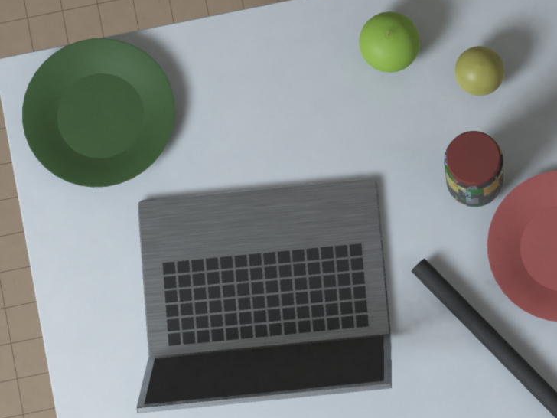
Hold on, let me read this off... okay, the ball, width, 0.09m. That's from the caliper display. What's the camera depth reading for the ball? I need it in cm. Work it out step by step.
Actual span: about 9.0 cm (as stated)
Endpoints: (454, 71), (503, 71)
Span in pixels = 503 - 454 = 49 px
Focal length: about 2880 px
Depth = focal length * actual span / span in pixels = 2880 * 9.0 / 49 = 529.0 cm
